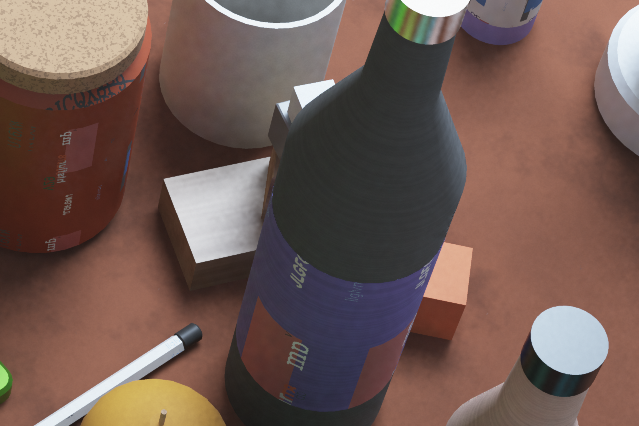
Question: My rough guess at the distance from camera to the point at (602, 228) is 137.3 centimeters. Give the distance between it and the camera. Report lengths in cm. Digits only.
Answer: 126.4

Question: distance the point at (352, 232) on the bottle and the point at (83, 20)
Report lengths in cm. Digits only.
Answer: 17.4

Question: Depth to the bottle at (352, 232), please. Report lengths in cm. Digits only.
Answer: 101.3

